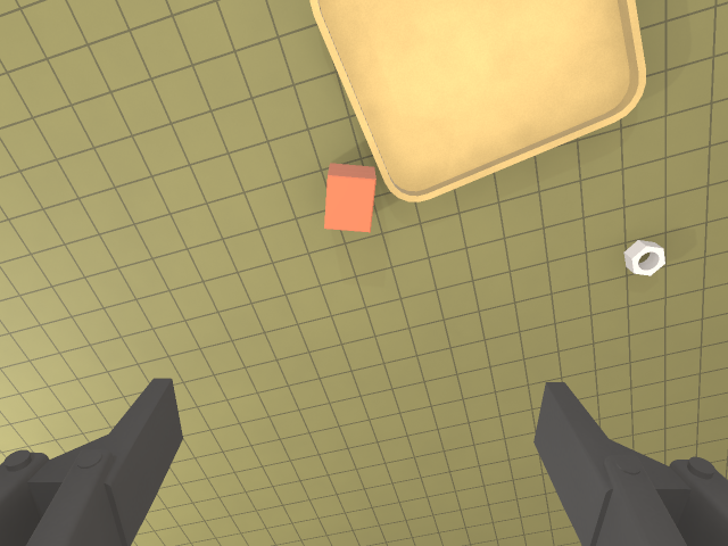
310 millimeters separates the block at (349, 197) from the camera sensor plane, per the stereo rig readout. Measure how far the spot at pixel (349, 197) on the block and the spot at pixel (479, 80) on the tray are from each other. 113 millimeters.
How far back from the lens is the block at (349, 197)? 310 millimeters.
